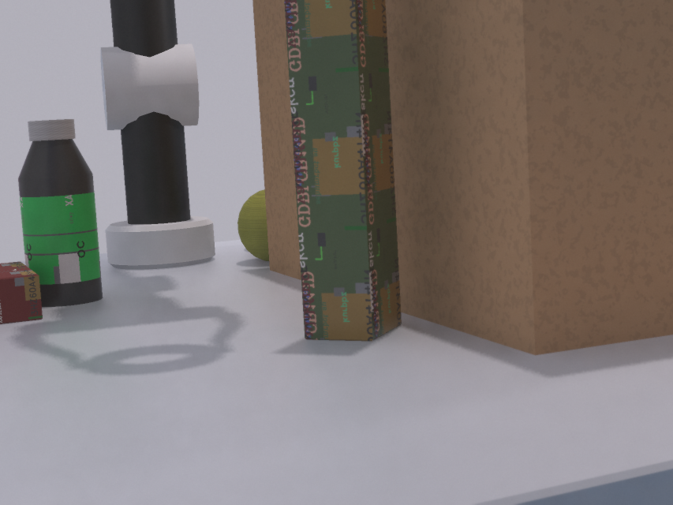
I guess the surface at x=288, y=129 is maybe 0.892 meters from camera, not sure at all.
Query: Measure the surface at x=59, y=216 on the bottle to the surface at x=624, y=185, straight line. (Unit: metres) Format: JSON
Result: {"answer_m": 0.379}
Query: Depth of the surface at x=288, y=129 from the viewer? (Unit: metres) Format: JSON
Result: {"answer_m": 0.803}
